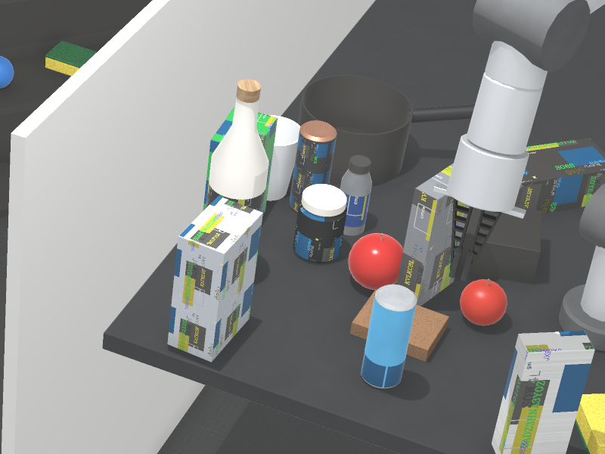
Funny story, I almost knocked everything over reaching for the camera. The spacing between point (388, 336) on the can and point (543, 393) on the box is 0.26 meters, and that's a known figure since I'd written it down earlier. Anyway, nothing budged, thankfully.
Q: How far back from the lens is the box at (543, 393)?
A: It's 2.57 meters away.
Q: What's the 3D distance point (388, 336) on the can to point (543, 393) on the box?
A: I get 0.26 meters.
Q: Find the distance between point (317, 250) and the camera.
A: The camera is 2.97 meters from point (317, 250).
